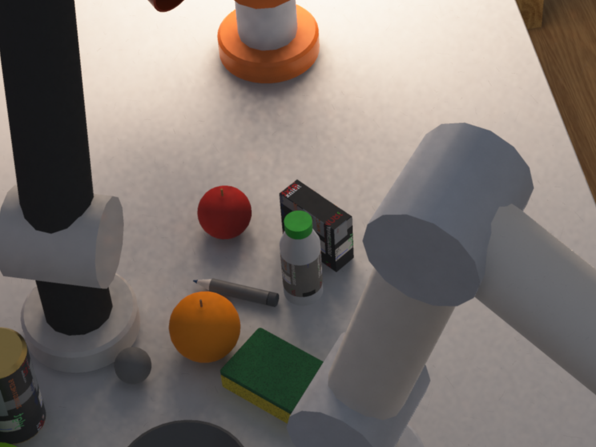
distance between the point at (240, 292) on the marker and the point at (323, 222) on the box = 0.4 feet
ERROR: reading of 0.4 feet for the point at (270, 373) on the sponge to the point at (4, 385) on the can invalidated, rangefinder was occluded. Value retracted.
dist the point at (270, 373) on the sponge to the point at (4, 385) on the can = 0.9 feet
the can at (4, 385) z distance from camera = 5.3 feet
